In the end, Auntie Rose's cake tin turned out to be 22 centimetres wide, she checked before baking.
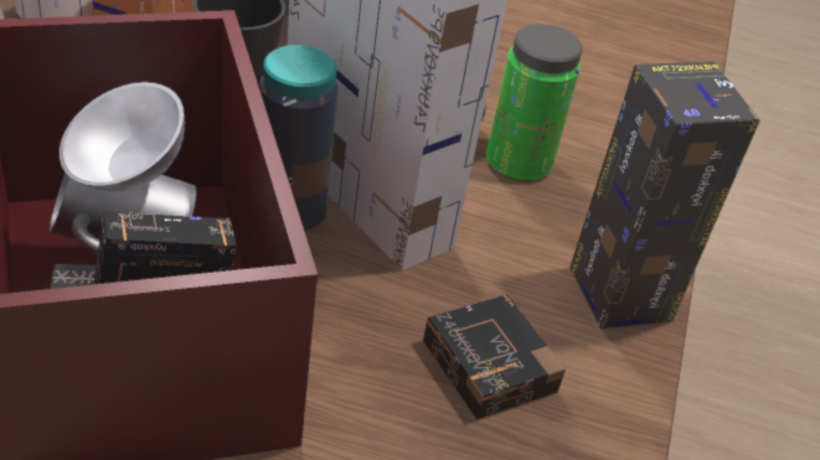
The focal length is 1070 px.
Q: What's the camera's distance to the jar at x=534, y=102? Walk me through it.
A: Physical size ~ 14.1 cm
Edge pixels: (511, 177), (554, 25)
Apparent size = sqrt((554 - 511)**2 + (177 - 25)**2) = 158 px
Depth = focal length * physical size / apparent size = 1070 * 14.1 / 158 = 95.5 cm
